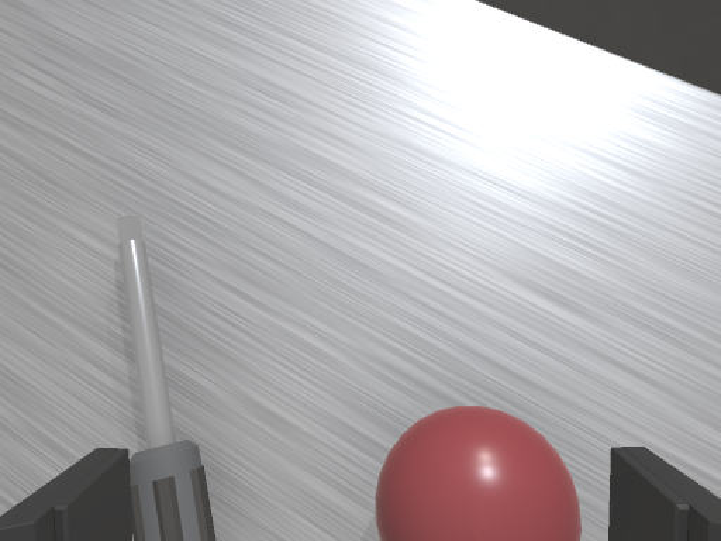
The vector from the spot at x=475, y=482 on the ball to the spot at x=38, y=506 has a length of 9 centimeters.
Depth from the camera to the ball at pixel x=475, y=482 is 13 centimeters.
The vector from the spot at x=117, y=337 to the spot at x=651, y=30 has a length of 115 centimeters.
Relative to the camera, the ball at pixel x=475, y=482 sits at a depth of 13 centimeters.
